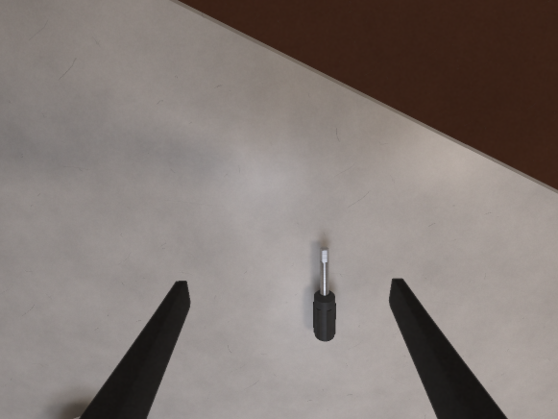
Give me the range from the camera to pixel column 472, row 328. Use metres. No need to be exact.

0.25 m

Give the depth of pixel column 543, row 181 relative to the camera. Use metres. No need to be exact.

1.13 m

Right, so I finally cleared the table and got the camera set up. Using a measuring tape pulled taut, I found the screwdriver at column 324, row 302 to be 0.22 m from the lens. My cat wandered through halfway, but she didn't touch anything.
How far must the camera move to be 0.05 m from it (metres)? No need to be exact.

0.17 m

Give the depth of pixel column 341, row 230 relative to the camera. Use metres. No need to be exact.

0.22 m

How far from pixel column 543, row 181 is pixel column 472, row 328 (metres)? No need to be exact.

1.2 m

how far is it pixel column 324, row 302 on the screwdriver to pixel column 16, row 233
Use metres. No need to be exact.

0.23 m

